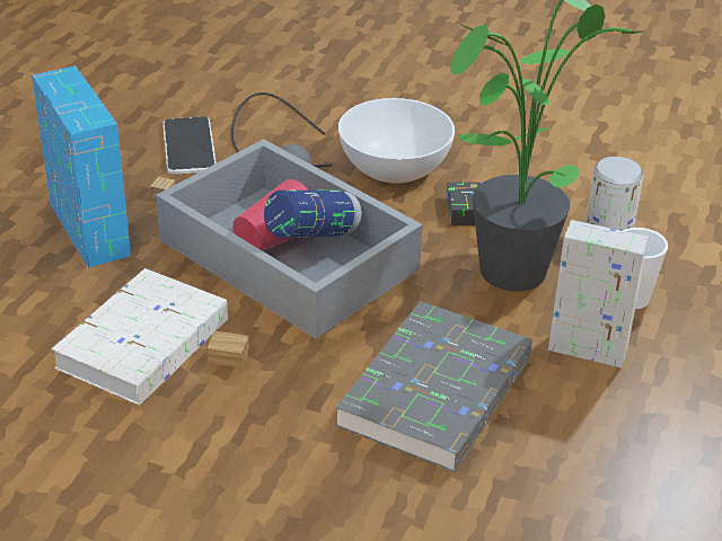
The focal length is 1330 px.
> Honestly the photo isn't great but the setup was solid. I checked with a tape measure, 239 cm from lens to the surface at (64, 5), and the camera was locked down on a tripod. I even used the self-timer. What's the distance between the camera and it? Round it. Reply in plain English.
Measured from the camera, the surface at (64, 5) is 239 cm away.
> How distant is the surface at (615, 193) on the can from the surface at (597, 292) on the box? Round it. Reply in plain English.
The straight-line distance between the surface at (597, 292) on the box and the surface at (615, 193) on the can is 22 cm.
